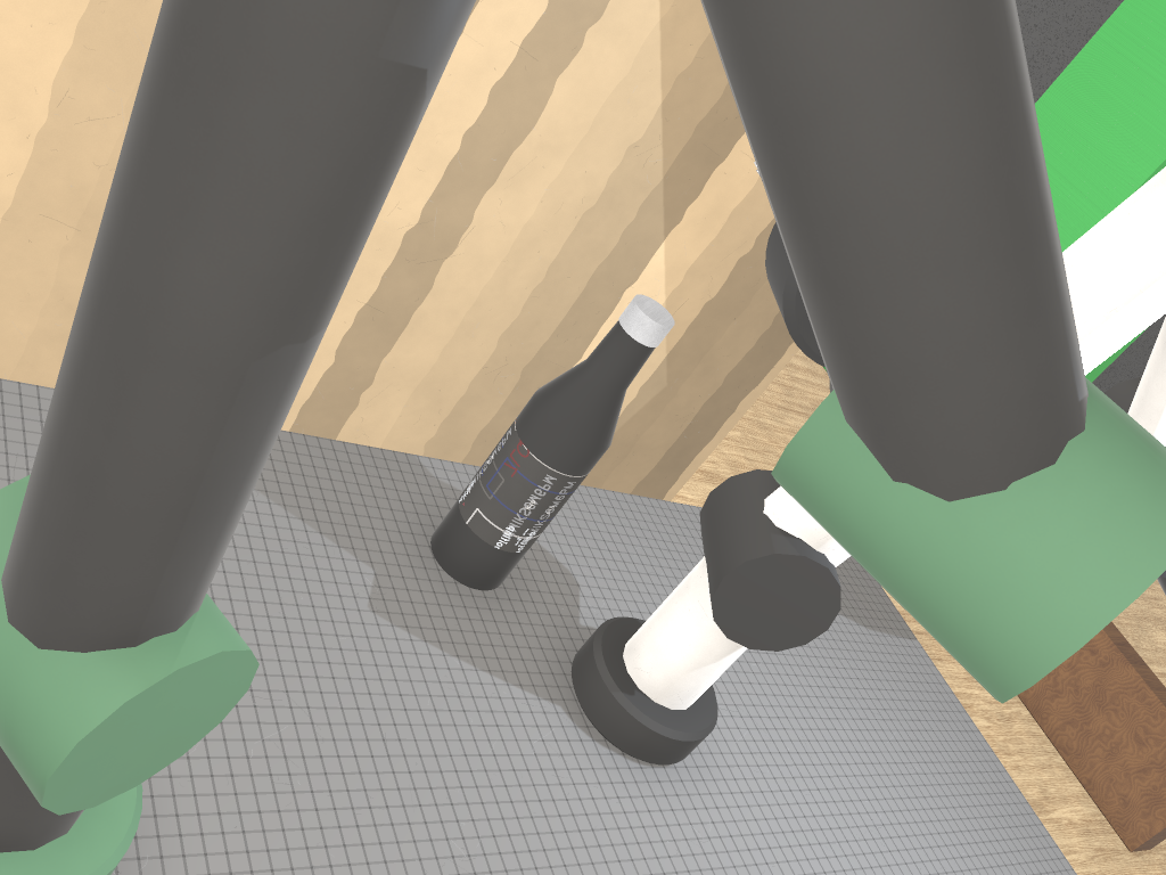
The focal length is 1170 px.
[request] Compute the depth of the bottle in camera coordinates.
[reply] Around 0.738 metres.
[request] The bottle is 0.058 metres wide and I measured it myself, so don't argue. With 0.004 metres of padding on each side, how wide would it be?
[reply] Going by the figure you gave, it's 0.066 metres.
